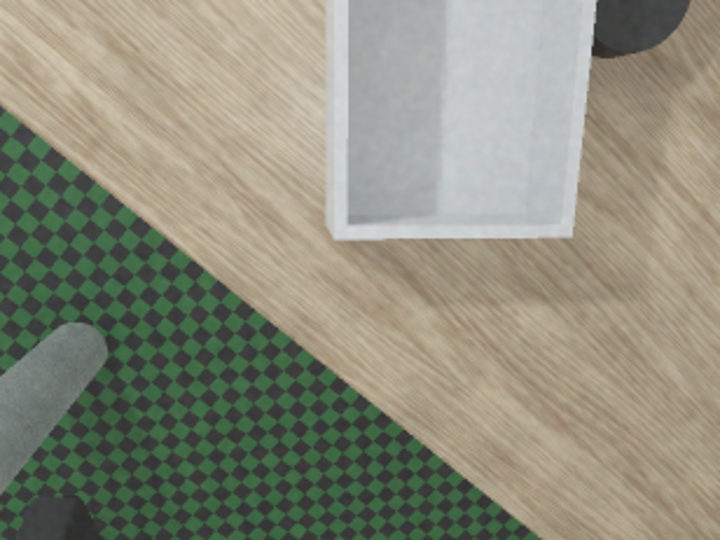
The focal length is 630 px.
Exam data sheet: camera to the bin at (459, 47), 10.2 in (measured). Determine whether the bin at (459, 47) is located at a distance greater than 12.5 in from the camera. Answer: No.
